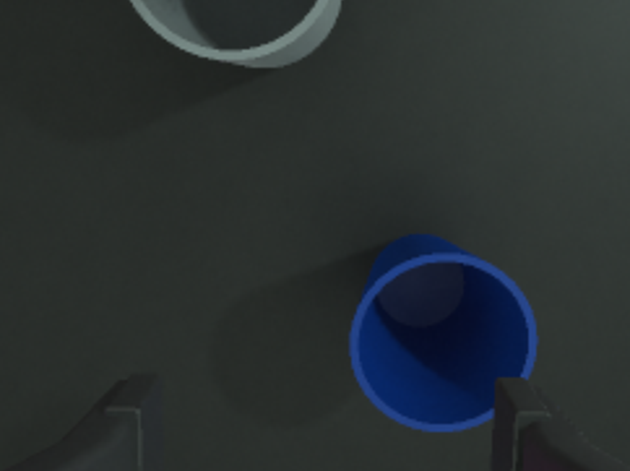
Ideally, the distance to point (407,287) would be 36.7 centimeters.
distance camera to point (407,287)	34.9 centimeters
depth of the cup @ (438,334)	34.1 centimeters
